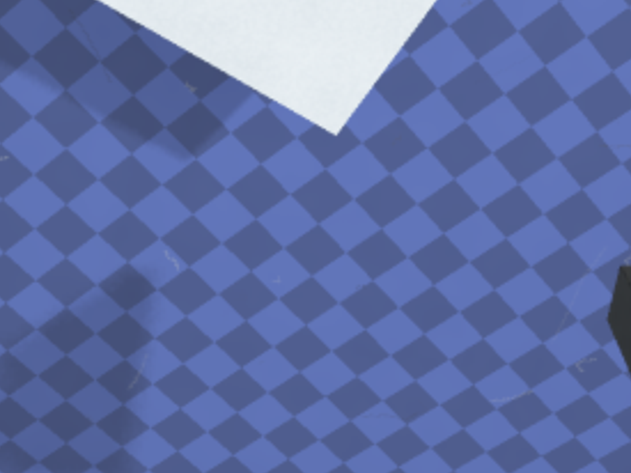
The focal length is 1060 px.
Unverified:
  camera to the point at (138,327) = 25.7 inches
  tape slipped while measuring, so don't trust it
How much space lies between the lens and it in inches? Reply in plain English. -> The point at (138,327) has a depth from the camera of 10.2 inches.
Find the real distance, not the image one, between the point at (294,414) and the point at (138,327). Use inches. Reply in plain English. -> The segment joining the point at (294,414) and the point at (138,327) has a length of 1.9 inches.
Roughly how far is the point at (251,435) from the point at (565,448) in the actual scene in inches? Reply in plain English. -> The segment joining the point at (251,435) and the point at (565,448) has a length of 3.2 inches.
